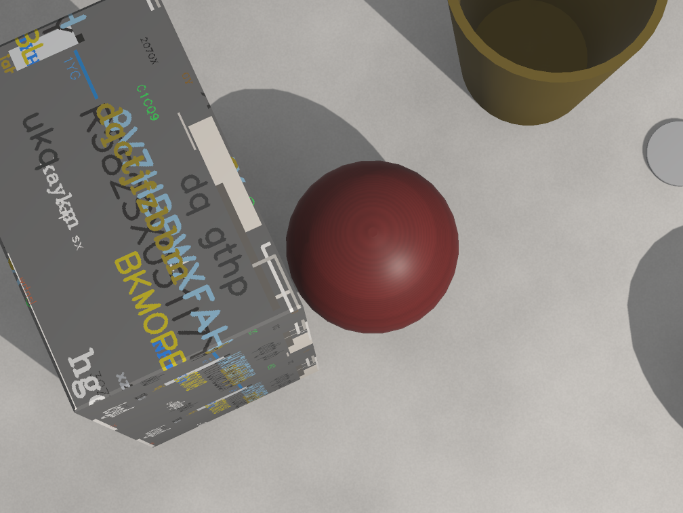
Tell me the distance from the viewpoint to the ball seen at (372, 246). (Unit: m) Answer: approximately 0.557 m
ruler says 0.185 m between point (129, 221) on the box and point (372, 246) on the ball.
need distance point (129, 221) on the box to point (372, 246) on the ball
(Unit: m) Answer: 0.185 m
